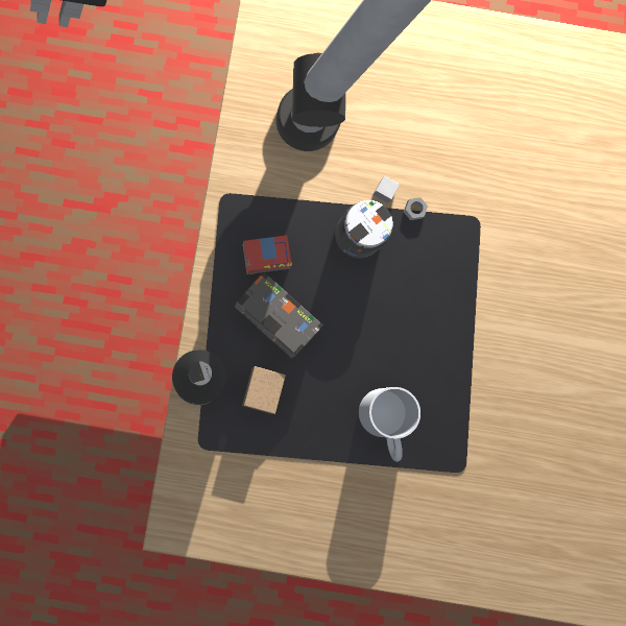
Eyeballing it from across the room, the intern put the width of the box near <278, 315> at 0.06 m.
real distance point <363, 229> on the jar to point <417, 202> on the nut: 0.15 m
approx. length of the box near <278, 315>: 0.12 m
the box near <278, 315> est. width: 0.07 m
